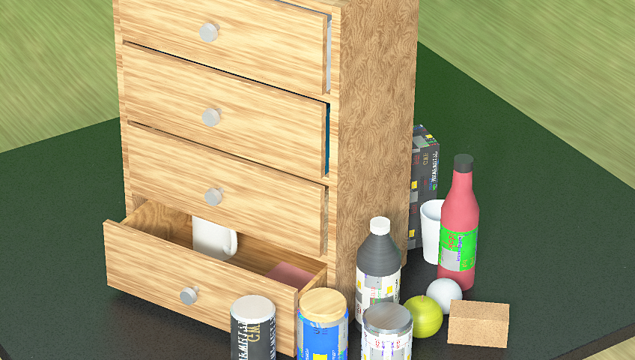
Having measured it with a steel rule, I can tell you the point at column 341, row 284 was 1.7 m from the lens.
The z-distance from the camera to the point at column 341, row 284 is 1.7 m.
